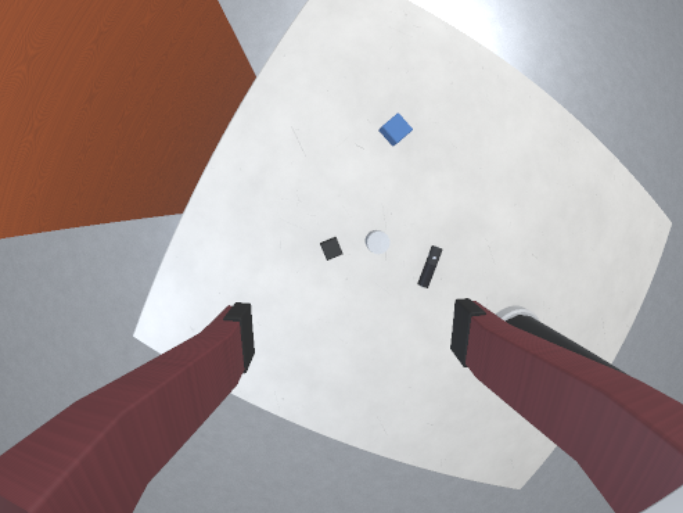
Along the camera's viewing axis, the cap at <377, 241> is 39 cm out.
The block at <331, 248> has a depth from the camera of 38.7 cm.
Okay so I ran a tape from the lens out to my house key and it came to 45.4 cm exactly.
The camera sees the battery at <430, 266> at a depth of 40.4 cm.
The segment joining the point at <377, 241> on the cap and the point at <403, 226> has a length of 4.2 cm.
